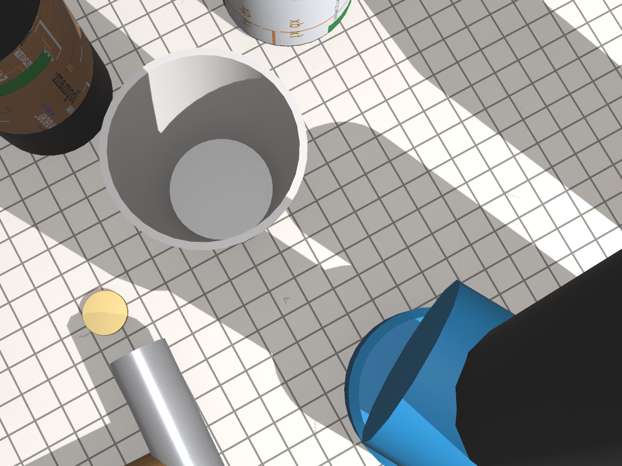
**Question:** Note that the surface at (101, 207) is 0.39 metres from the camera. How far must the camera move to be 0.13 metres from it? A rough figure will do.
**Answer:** 0.26 metres

